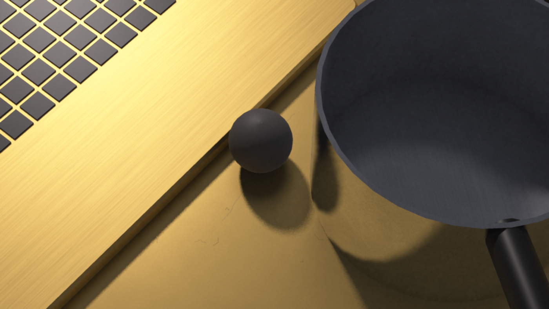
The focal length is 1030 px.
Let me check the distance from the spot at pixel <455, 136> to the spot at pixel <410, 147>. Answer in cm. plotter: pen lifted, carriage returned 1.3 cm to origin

3.1

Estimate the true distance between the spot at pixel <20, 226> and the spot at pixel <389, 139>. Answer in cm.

23.4

